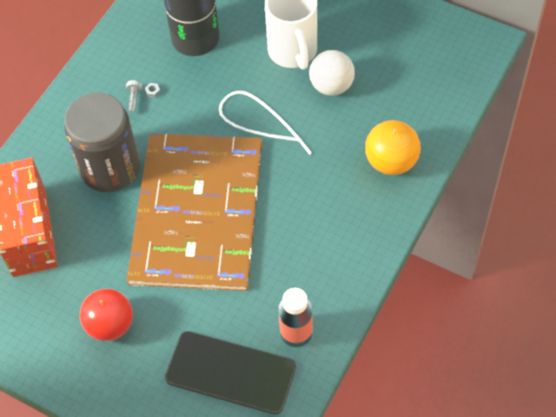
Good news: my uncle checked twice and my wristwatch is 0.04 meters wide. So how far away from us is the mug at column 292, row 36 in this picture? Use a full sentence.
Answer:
The depth of the mug at column 292, row 36 is 1.65 meters.
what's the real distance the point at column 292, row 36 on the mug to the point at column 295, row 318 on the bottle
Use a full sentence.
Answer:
The distance from the point at column 292, row 36 on the mug to the point at column 295, row 318 on the bottle is 0.46 meters.
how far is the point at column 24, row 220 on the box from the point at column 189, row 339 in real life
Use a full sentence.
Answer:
A string stretched from the point at column 24, row 220 on the box to the point at column 189, row 339 would measure 0.27 meters.
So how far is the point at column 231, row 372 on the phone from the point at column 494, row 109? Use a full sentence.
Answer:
As the crow flies, the point at column 231, row 372 on the phone to the point at column 494, row 109 is 0.77 meters.
